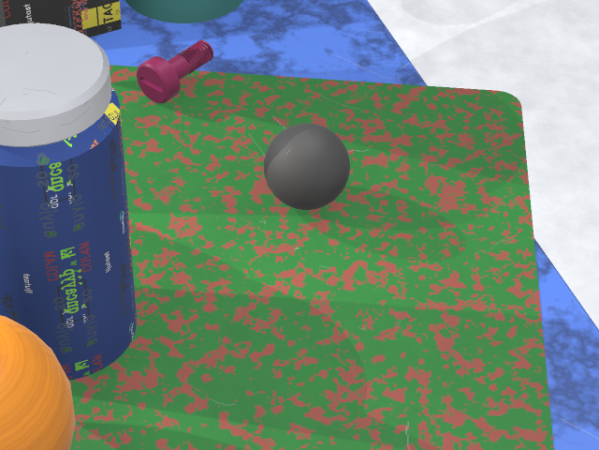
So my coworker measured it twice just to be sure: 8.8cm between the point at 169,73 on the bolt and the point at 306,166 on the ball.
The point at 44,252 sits 36.8cm from the camera.
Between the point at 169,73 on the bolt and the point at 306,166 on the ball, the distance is 8.8cm.
